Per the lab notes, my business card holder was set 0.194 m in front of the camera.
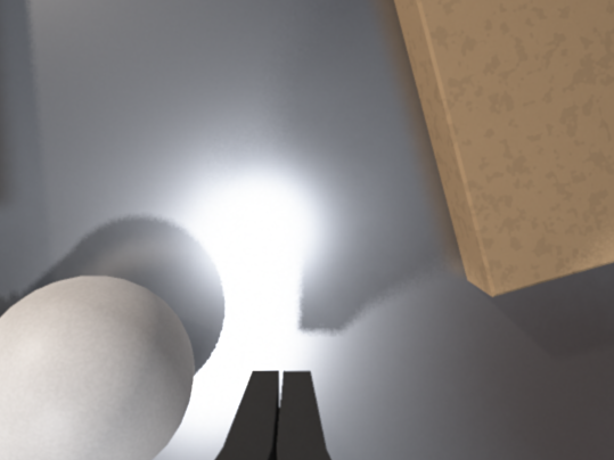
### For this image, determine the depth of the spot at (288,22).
0.133 m

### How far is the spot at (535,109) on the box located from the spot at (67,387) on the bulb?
0.124 m

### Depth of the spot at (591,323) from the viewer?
0.145 m

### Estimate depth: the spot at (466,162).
0.118 m

